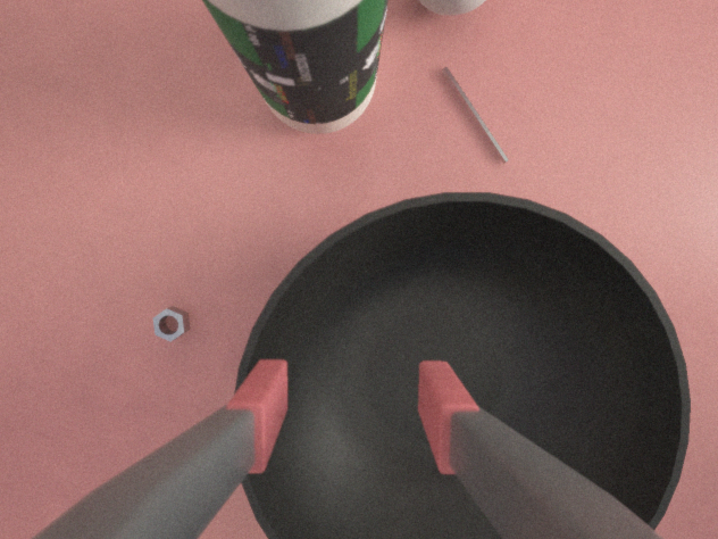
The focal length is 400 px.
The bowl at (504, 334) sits 17.8 cm from the camera.
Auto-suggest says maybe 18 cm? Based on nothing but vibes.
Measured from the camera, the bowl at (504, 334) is 17.8 cm away.
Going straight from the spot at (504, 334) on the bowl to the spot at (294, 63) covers 13.8 cm.
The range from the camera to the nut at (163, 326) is 17.7 cm.
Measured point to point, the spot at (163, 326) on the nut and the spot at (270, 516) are 9.1 cm apart.
